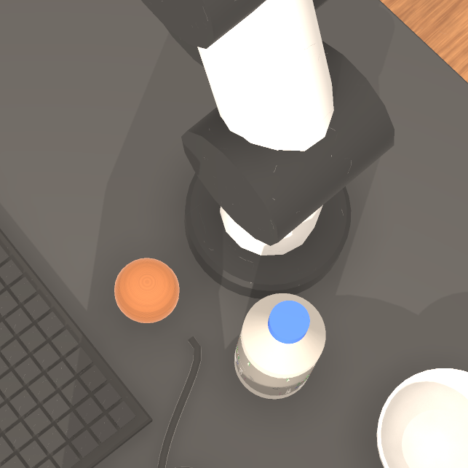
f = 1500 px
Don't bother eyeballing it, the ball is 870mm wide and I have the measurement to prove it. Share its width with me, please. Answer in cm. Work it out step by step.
870mm can't be right, so I'll go by the picture.
Depth ≈ 121.9 cm
Edges: (124, 268), (169, 313)
Apparent size = √((169 − 124)² + (313 − 268)²) = 64 px
Actual size = depth × apparent size / focal length = 121.9 × 64 / 1500 = 5.2 cm
